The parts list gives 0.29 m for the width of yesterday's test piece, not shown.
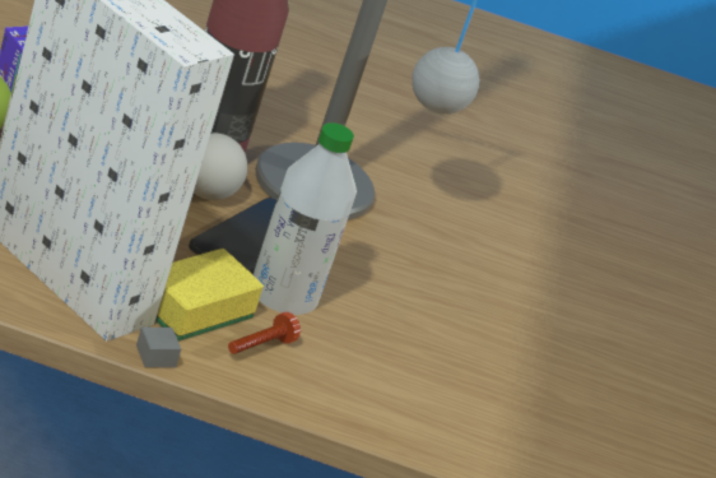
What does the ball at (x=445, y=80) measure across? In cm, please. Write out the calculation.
Depth ≈ 201.2 cm
Edge pixels: (412, 80), (478, 80)
Span in the image = 478 − 412 = 66 px
Focal length ≈ 2050 px
True span = depth × span in the image ÷ focal length = 201.2 × 66 ÷ 2050 = 6.5 cm
